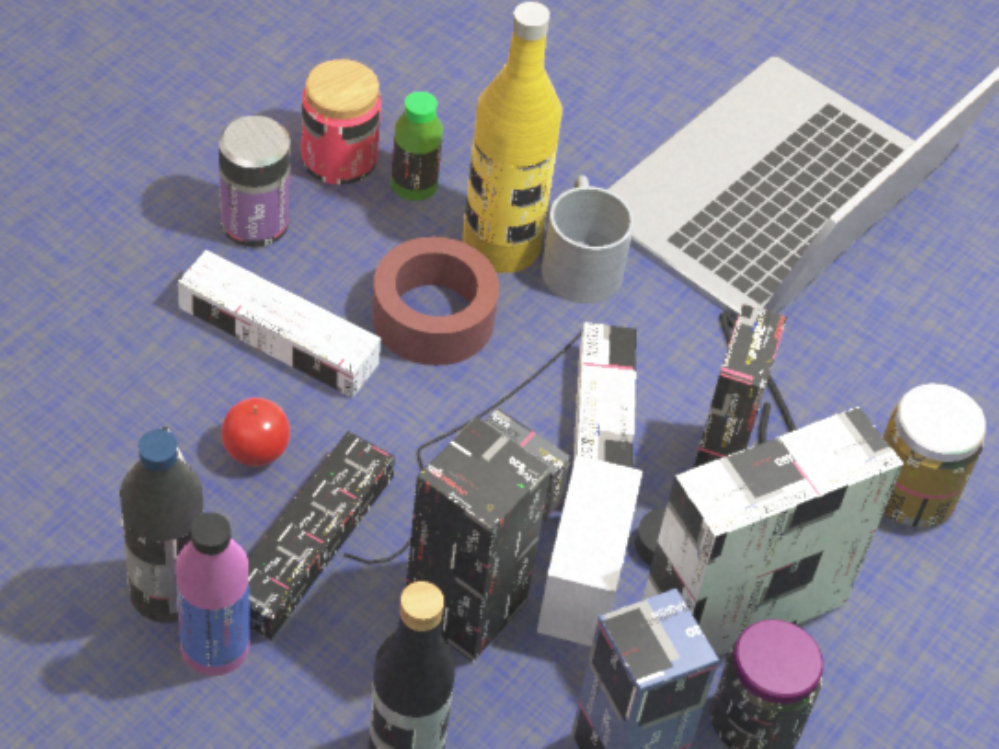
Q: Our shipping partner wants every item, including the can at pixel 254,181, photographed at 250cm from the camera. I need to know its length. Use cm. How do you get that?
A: Depth ≈ 192.7 cm
Edges: (254, 116), (254, 247)
Apparent size = 247 − 116 = 131 px
Focal length ≈ 2040 px
True size = depth × apparent size ÷ focal length = 192.7 × 131 ÷ 2040 = 12.4 cm
